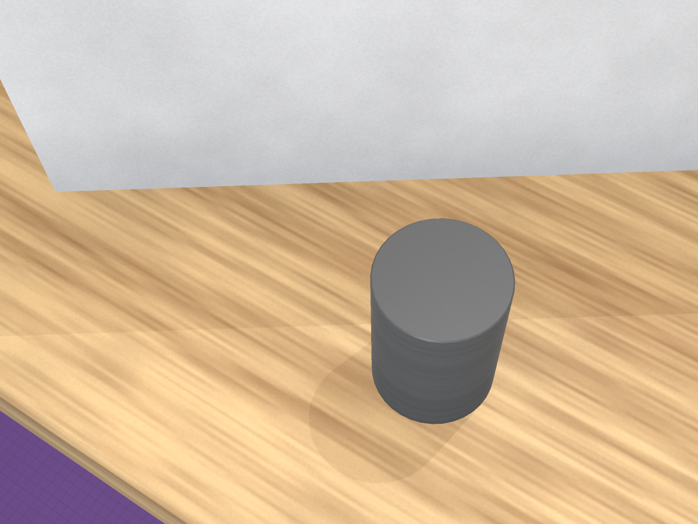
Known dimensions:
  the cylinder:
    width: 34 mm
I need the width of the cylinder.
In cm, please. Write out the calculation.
Physical size ≈ 3.4 cm, as given
There's nothing to calculate: the width is 3.4 cm.
